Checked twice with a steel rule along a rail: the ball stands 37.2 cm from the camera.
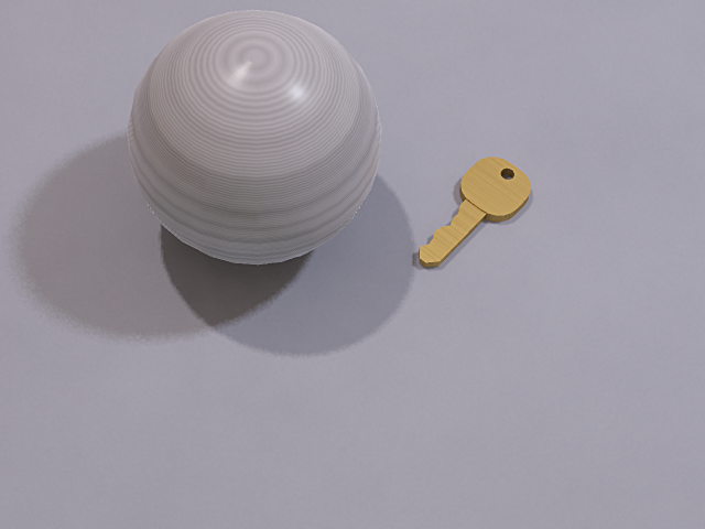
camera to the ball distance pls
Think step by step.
Depth = 37.2 cm (from the question)
There's nothing to calculate: the depth is 37.2 cm.
